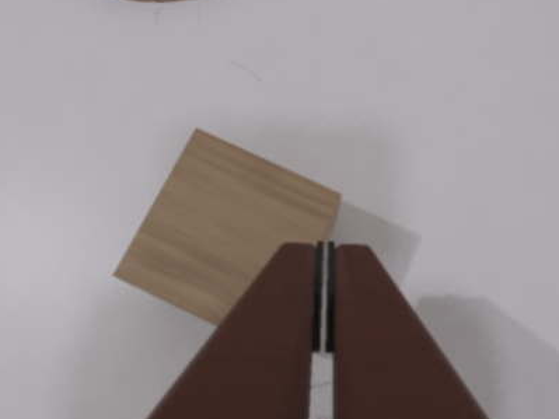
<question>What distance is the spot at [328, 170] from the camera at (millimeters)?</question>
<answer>178</answer>
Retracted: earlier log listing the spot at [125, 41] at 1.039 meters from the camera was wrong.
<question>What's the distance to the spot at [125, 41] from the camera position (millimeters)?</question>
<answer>190</answer>
